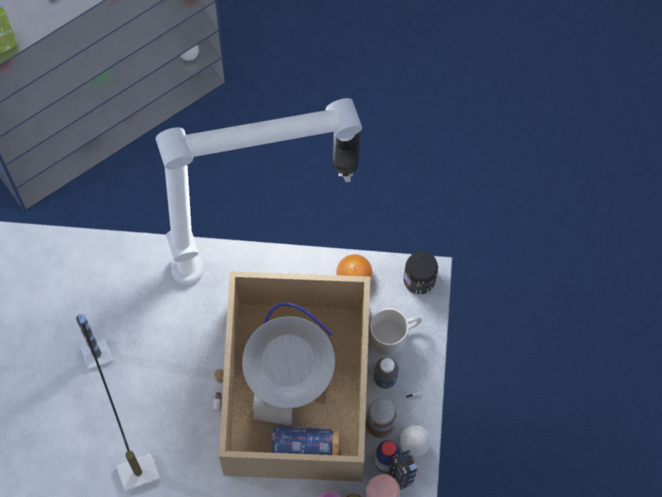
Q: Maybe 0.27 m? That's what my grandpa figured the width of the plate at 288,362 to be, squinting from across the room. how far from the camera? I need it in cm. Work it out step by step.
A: Physical size: about 19.6 cm
Endpoints: (242, 362), (334, 362)
Apparent size = 334 - 242 = 92 px
Focal length: about 1850 px
Depth = focal length * physical size / apparent size = 1850 * 19.6 / 92 = 394.1 cm
